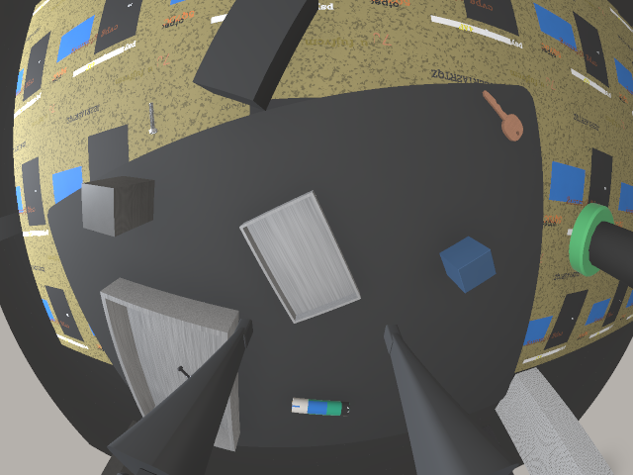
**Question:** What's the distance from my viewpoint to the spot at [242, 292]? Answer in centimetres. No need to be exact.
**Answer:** 22

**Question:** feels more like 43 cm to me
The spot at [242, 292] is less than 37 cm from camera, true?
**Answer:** Yes.

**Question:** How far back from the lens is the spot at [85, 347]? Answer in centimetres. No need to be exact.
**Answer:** 27

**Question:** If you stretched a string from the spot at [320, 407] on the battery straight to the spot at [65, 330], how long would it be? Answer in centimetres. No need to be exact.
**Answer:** 42

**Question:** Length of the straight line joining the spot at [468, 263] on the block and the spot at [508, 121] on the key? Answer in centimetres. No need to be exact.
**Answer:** 13

